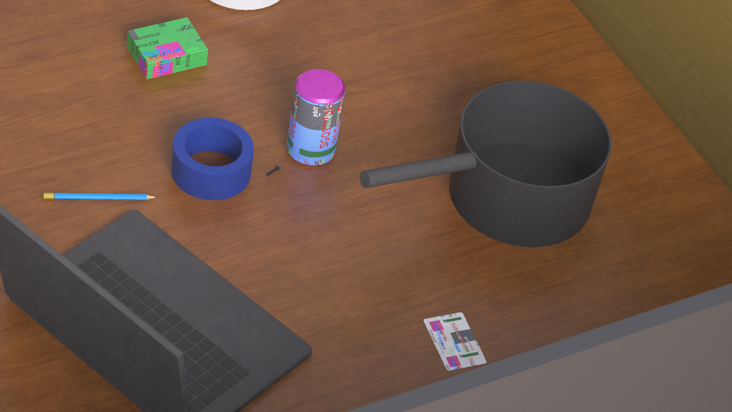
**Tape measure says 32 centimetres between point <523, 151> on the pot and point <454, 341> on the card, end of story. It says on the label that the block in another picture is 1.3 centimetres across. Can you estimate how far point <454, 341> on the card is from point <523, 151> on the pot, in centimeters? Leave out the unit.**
32

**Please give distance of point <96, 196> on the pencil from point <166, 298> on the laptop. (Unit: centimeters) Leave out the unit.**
17

